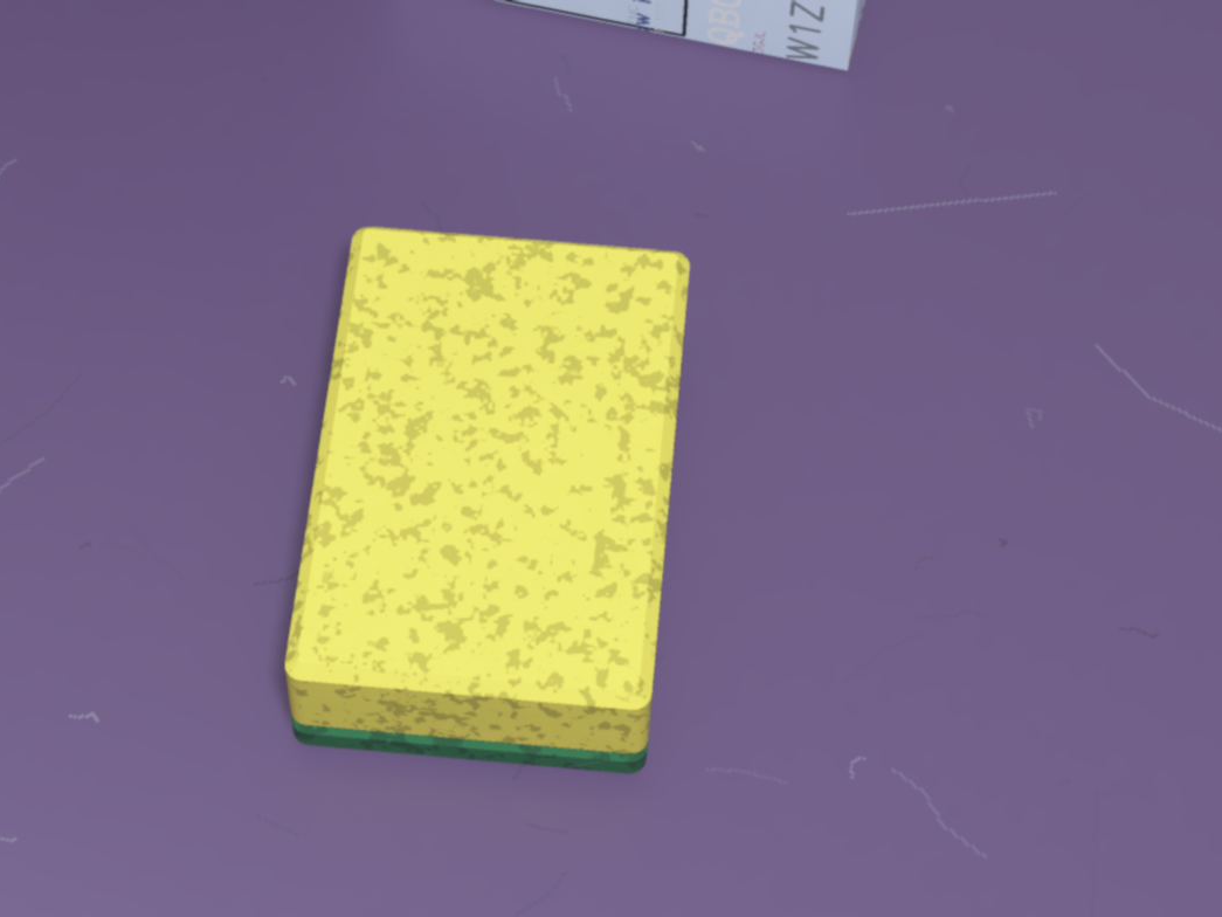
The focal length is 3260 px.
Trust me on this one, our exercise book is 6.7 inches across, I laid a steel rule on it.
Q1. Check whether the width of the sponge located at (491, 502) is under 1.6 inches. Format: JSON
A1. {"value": false}

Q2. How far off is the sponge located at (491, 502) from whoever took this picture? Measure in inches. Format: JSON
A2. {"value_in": 20.5}

